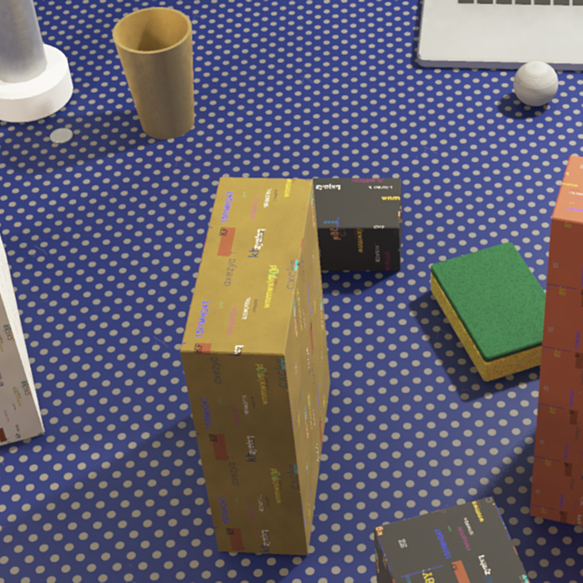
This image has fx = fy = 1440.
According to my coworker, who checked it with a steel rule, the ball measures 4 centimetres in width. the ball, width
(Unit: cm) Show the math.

Physical size = 4.0 cm (given)
There's nothing to calculate: the width is 4.0 cm.
